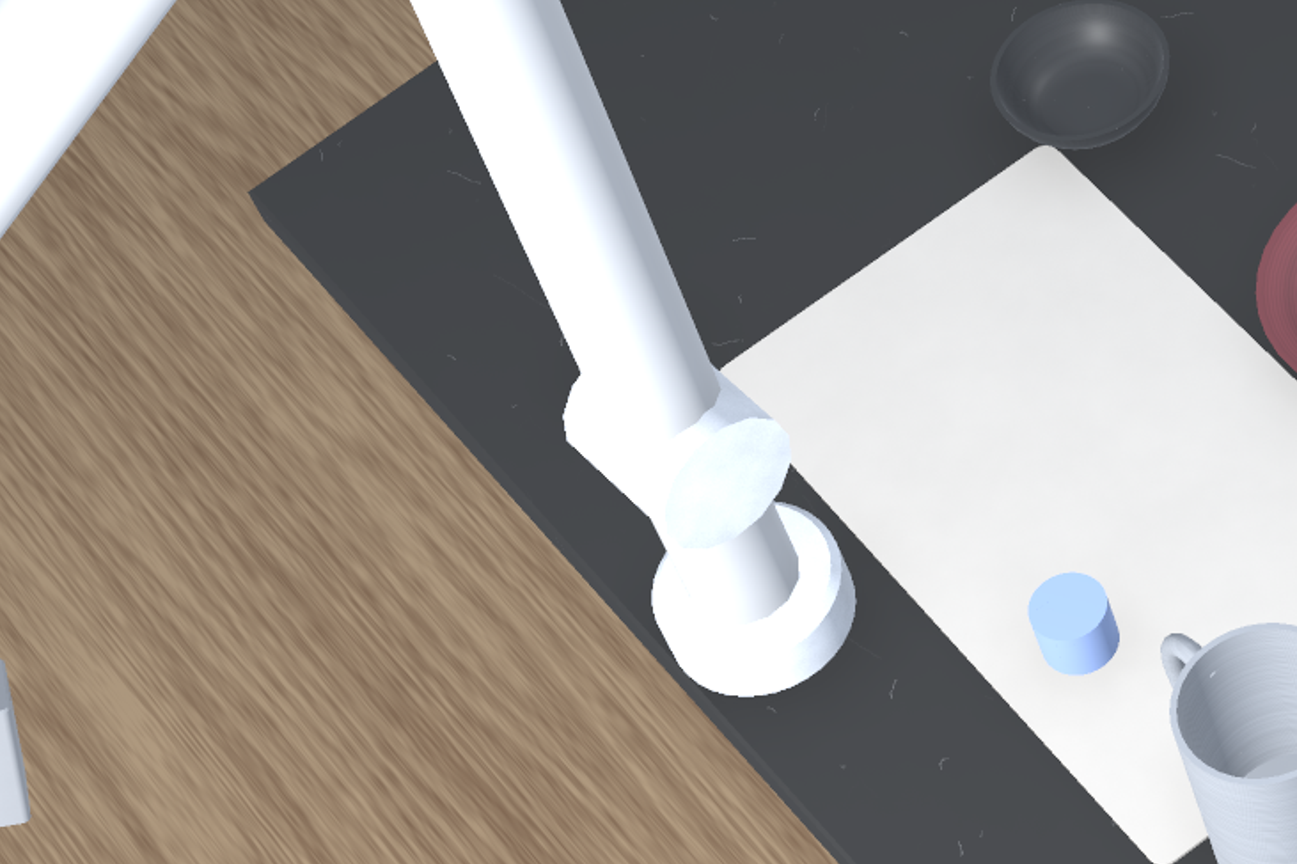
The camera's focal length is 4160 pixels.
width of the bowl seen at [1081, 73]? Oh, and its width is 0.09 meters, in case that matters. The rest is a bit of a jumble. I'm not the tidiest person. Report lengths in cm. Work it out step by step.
True span ≈ 9.0 cm (your figure)
Answer: 9.0 cm
